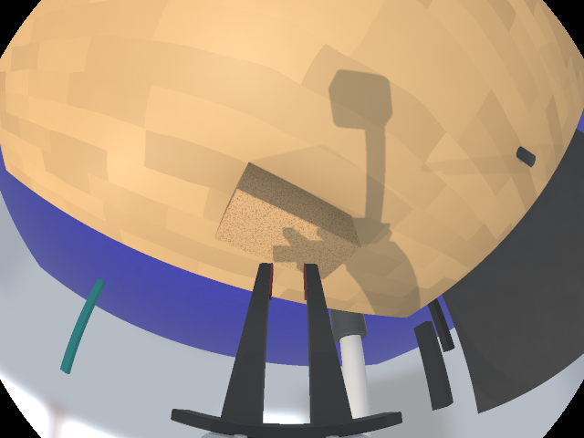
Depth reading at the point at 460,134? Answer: That's 15cm.
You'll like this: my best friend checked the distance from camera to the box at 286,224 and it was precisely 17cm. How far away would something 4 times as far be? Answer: That would be 68cm.
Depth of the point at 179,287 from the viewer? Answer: Depth: 170cm.
